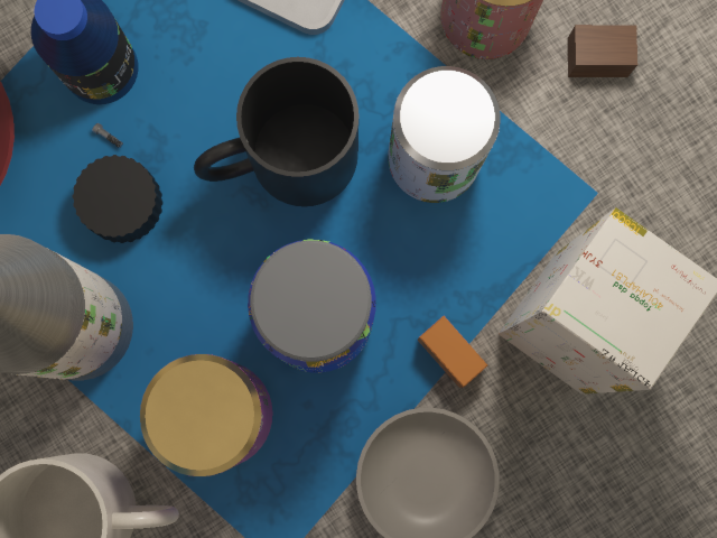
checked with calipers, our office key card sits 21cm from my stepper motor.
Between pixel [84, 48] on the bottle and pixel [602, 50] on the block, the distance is 35cm.
